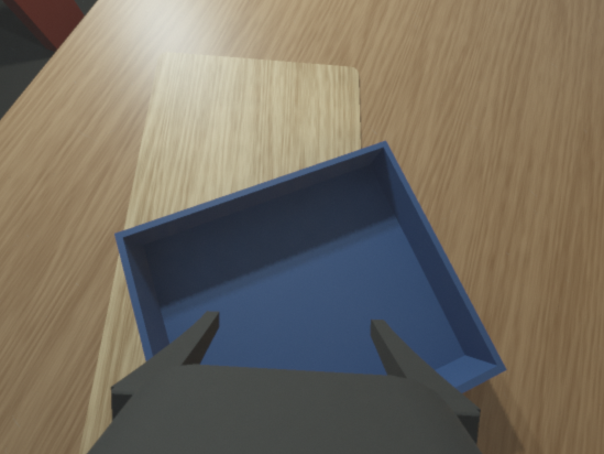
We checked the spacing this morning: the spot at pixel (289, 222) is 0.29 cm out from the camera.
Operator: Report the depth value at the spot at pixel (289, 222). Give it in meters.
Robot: 0.29 cm can't be right. It looks like about 0.29 m.
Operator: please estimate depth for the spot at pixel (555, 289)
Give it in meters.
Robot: Looks like 0.31 m.
